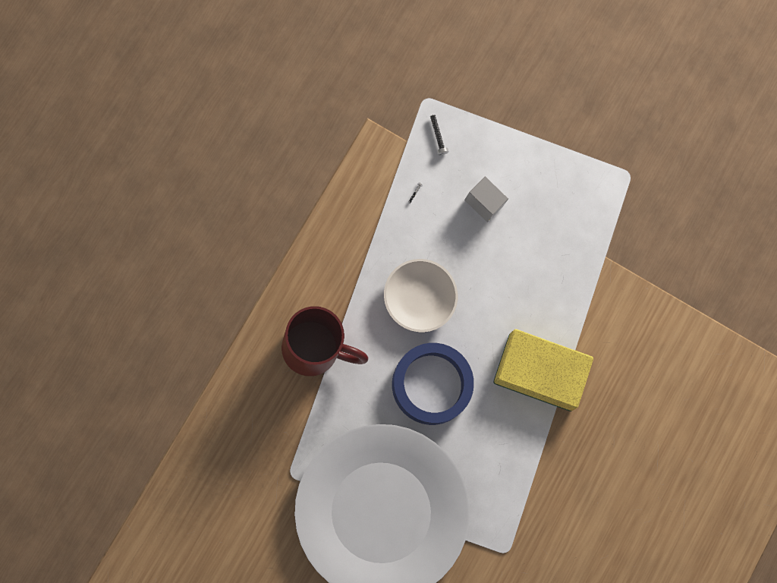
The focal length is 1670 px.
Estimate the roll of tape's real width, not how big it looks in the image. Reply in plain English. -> I'd say 0.1 m.
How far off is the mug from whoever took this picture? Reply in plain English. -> Approximately 2.11 m.
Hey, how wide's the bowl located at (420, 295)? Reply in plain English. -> It measures about 0.09 m.
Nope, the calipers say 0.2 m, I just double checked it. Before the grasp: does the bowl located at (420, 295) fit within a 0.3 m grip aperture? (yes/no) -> Yes
